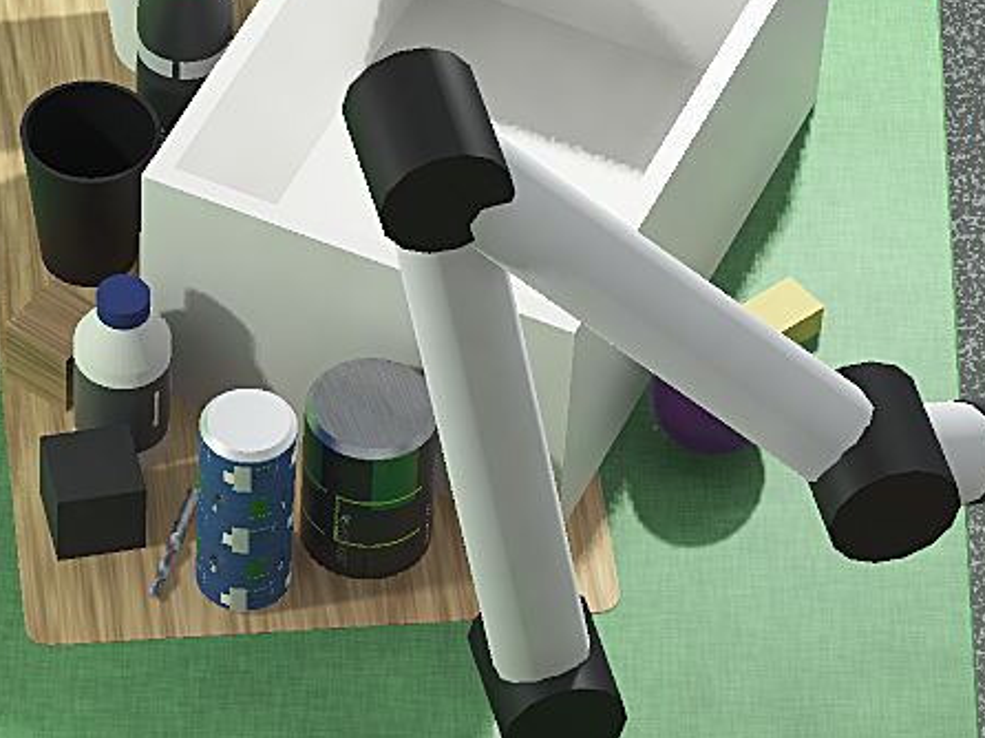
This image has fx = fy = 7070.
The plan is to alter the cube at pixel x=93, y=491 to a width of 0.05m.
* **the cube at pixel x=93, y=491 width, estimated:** 0.06m
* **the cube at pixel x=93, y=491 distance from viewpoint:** 3.9m
